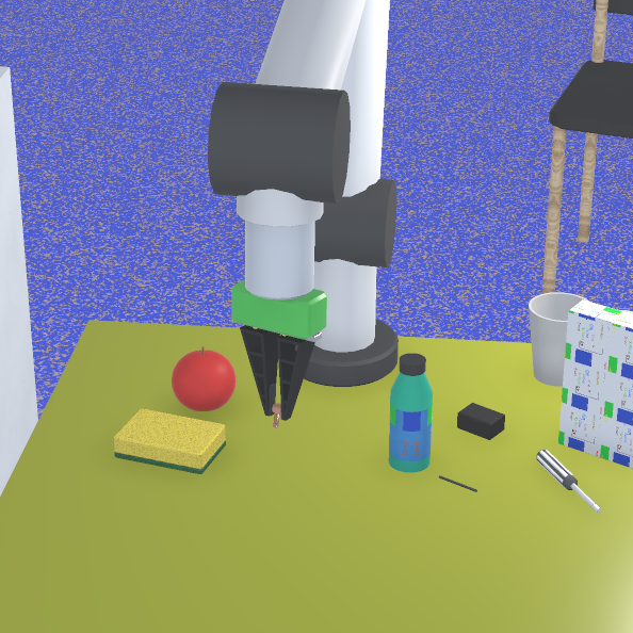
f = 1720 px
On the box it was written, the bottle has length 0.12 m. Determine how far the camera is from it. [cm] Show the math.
True span = 12.0 cm (given)
Opposite edges: (409, 472), (412, 353)
Span in the image = sqrt((412 - 409)**2 + (472 - 353)**2) = 119 px
Depth = focal length * true span / span in the image = 1720 * 12.0 / 119 = 173.4 cm
